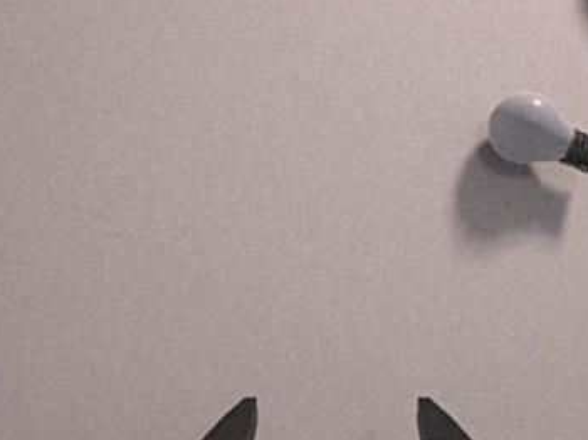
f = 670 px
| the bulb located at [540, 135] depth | 9.1 inches. |
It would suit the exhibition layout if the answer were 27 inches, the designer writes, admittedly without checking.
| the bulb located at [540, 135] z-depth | 9.1 inches. |
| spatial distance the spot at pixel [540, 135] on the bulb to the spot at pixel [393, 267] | 2.8 inches. |
